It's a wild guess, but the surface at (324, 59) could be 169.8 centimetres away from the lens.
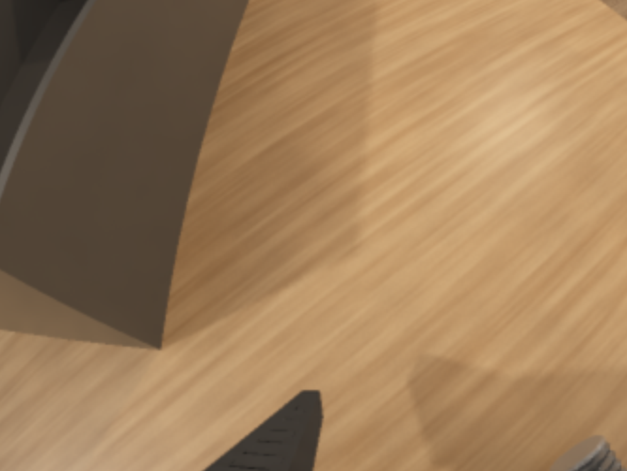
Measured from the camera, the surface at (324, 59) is 20 centimetres away.
